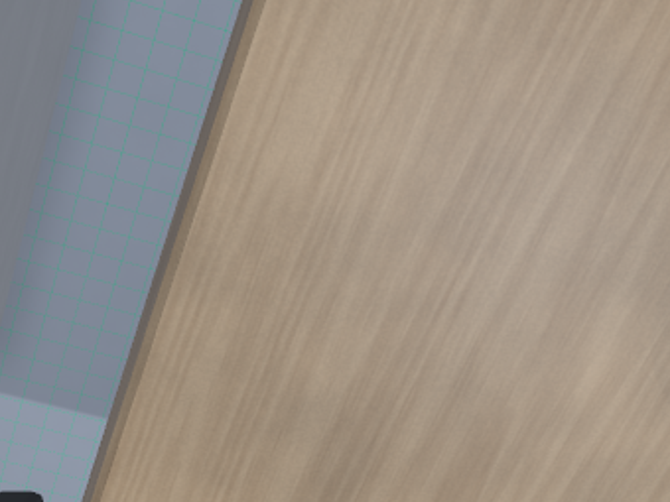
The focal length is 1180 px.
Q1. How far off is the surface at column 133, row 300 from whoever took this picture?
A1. 43.8 inches

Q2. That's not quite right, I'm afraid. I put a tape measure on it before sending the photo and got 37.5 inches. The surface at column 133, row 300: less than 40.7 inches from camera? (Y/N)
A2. Y

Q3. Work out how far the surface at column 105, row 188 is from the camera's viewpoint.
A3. 35.5 inches

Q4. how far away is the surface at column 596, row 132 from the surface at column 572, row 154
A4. 0.2 inches

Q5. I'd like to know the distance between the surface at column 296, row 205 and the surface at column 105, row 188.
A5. 28.2 inches

